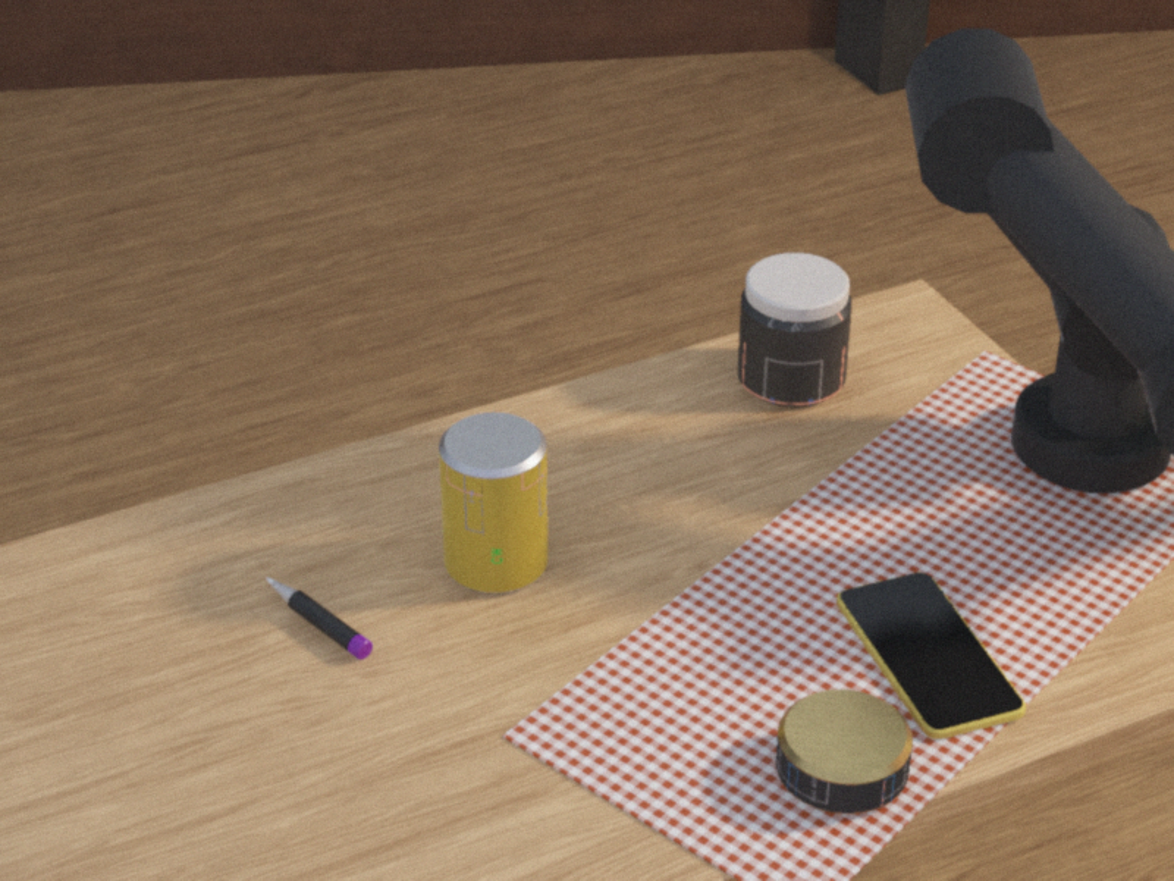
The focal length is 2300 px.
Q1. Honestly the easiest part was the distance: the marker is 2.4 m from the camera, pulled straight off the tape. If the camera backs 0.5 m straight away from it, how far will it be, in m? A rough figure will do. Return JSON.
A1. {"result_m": 2.9}

